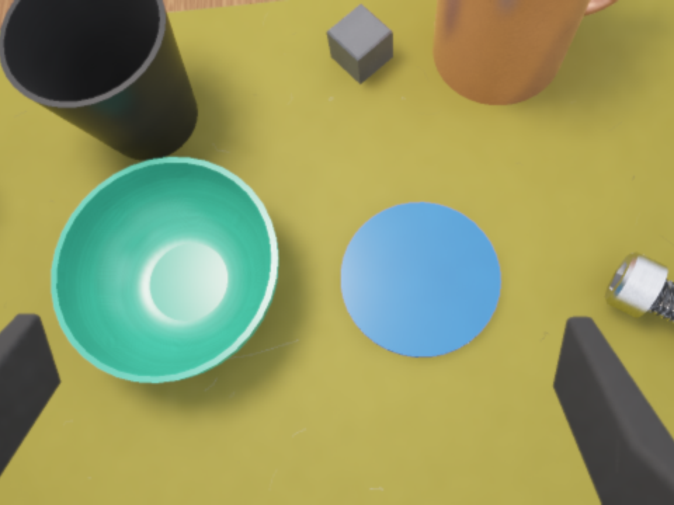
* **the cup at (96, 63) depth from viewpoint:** 366 millimetres
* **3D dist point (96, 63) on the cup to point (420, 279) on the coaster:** 234 millimetres
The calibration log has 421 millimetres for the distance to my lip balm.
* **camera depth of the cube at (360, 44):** 355 millimetres
